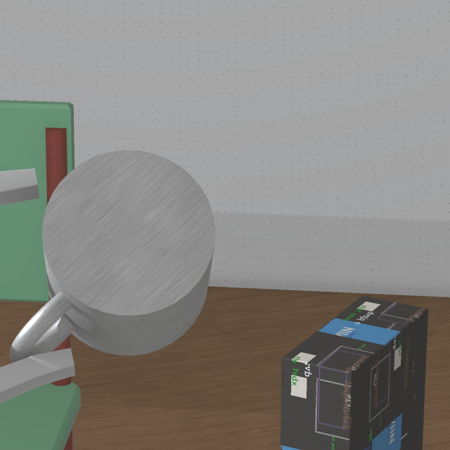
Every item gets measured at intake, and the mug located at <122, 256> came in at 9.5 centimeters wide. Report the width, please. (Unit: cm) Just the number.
9.5
